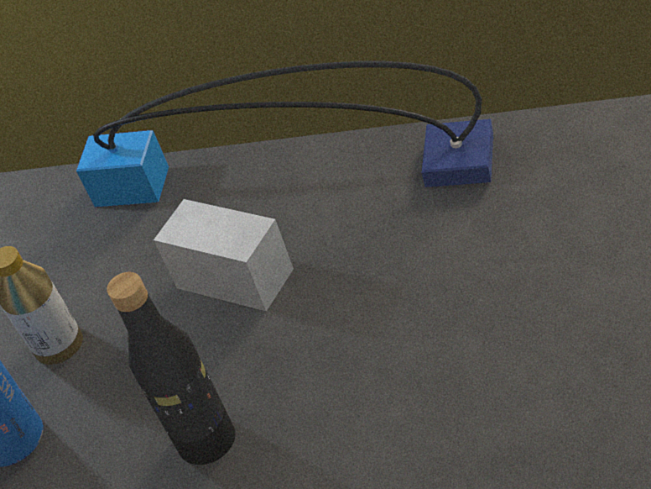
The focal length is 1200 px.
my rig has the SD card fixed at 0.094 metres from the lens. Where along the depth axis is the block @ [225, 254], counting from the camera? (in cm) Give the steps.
Actual size ≈ 14.6 cm
Edge pixels: (157, 236), (291, 270)
Size in pixels = √((291 - 157)² + (270 - 236)²) = 138 px
Depth = focal length × actual size / size in pixels = 1200 × 14.6 / 138 = 127.0 cm
